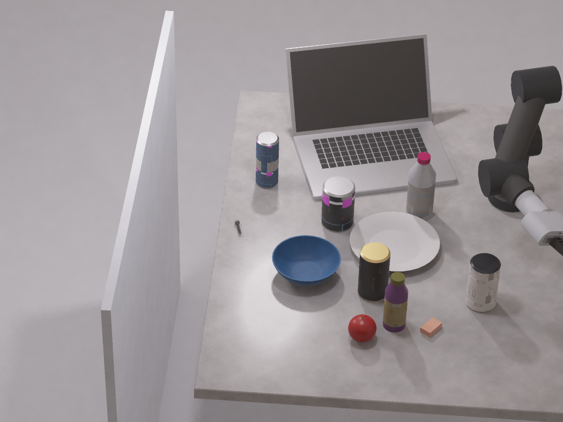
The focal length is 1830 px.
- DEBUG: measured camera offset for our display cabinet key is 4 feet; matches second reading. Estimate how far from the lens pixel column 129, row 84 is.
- approximately 19 feet
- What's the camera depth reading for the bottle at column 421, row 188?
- approximately 13.6 feet
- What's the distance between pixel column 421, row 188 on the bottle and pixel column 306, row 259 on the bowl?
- approximately 1 foot
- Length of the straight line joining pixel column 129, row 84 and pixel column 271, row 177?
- approximately 5.3 feet
